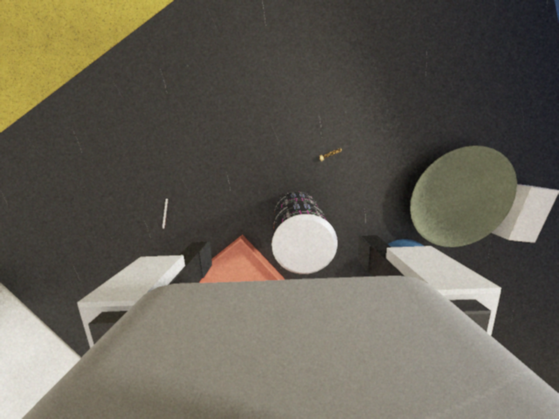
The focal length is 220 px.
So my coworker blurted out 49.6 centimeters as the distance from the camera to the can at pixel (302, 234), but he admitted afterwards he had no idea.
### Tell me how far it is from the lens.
approximately 21.5 centimeters

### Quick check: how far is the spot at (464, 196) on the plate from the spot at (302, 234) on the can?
approximately 27.8 centimeters

